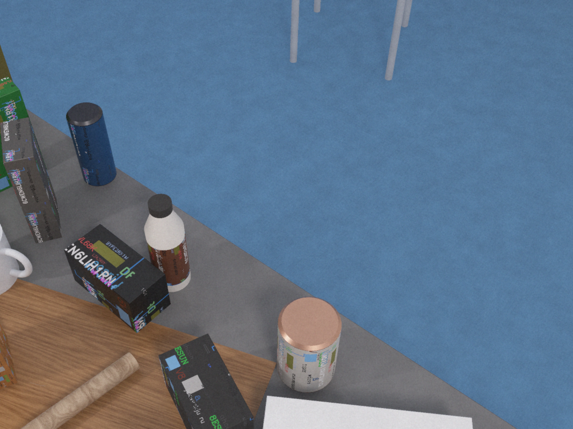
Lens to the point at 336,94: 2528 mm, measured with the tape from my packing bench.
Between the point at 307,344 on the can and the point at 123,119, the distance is 1822 mm.
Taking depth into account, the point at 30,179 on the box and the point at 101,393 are 302 mm apart.
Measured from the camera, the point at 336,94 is 2528 mm away.
